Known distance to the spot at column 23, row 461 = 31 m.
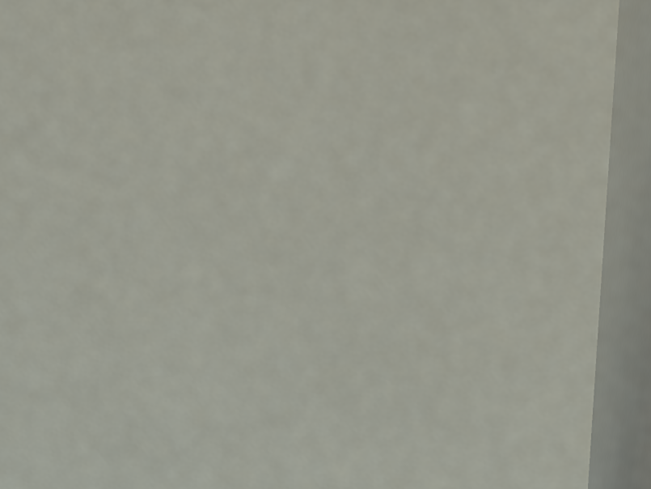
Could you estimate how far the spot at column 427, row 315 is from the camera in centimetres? 27.5cm
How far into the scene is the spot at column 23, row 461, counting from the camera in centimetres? About 30.7cm, going by the photo. Is 31 m a typo?
